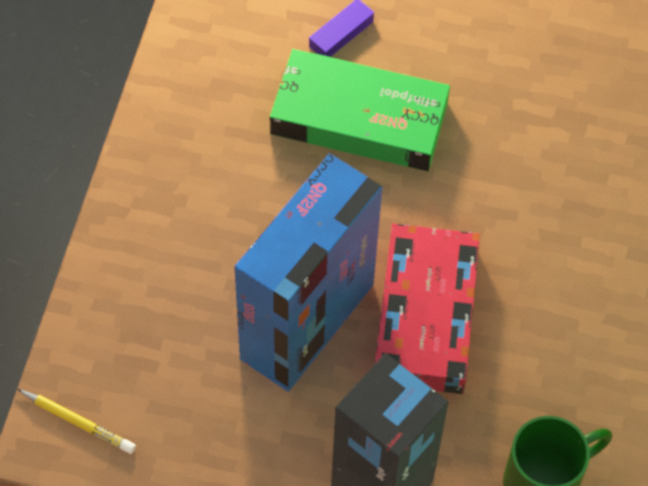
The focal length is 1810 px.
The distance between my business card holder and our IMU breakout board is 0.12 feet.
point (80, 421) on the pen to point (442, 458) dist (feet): 1.2
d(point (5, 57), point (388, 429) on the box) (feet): 5.6
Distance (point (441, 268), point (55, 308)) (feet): 1.3
